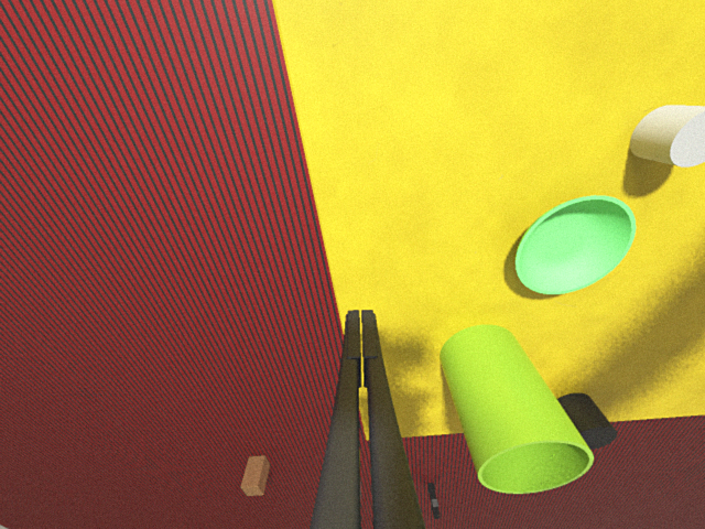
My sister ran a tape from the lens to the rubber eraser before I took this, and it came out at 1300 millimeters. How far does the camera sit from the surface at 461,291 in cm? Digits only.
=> 27.3
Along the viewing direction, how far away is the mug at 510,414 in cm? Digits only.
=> 21.7
